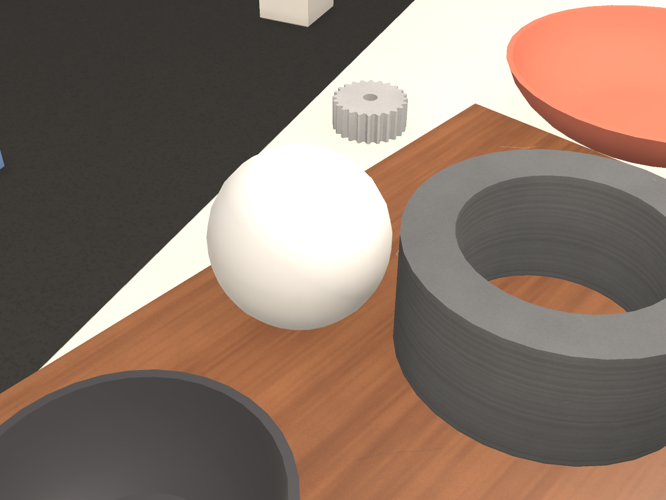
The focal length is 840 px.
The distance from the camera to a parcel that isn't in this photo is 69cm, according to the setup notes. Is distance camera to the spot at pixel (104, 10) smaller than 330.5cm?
Yes
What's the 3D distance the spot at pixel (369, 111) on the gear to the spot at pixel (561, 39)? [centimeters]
12.9
